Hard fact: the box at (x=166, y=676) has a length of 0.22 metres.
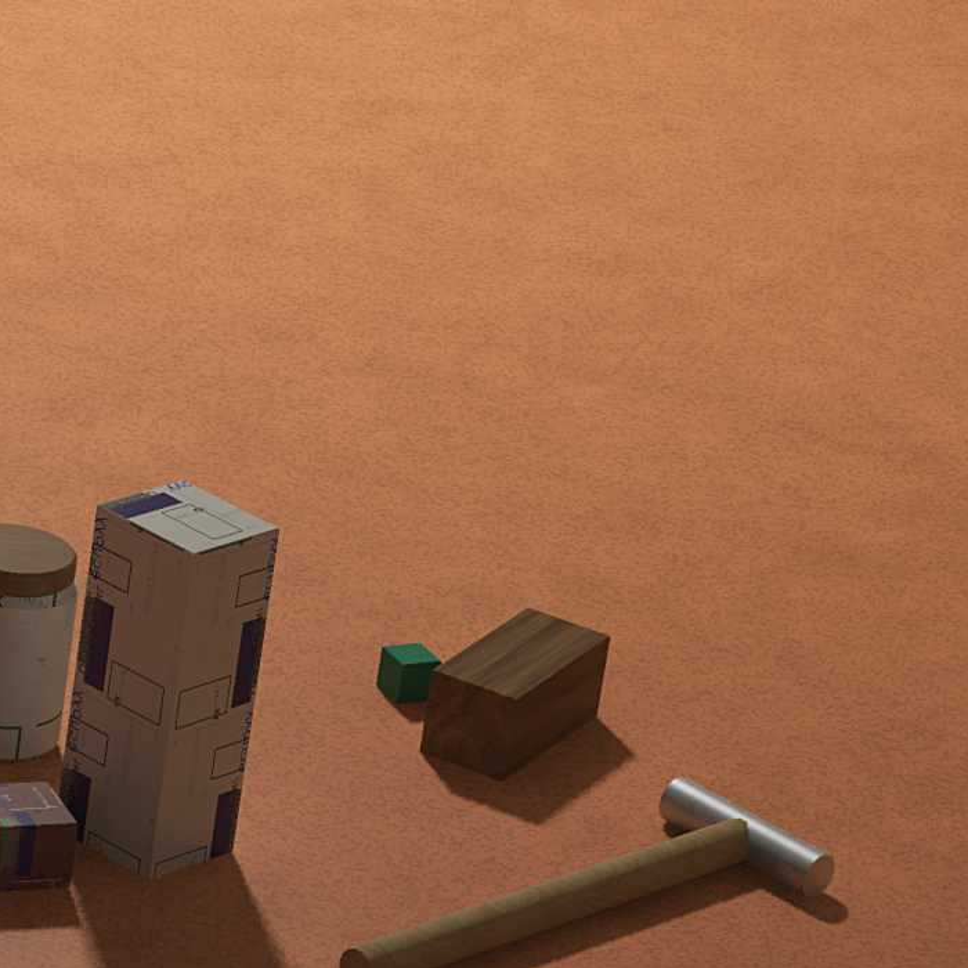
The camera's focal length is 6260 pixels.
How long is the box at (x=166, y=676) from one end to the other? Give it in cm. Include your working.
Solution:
Real size ≈ 22.0 cm (your figure)
Answer: 22.0 cm
